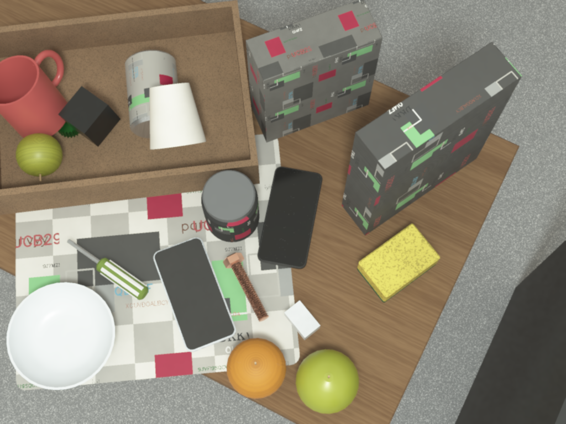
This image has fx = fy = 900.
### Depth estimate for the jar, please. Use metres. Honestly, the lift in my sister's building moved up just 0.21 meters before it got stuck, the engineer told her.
1.189 meters

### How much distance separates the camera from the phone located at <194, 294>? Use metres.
1.248 meters

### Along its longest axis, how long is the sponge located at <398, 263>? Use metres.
0.1 meters

